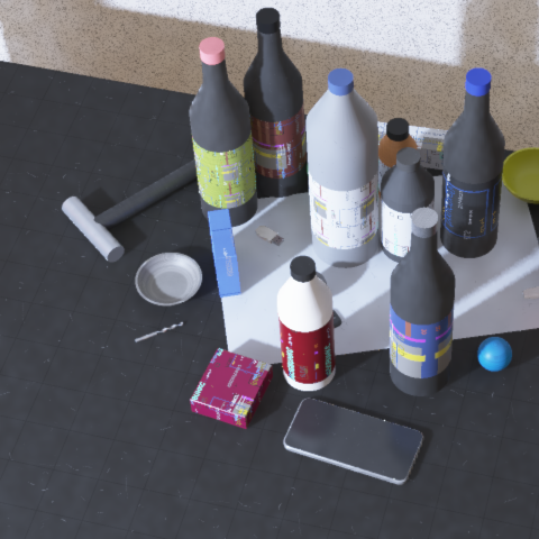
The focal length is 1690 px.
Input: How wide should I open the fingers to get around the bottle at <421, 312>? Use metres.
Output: About 0.07 metres
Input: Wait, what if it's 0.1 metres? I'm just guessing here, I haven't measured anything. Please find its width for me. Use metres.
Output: About 0.07 metres
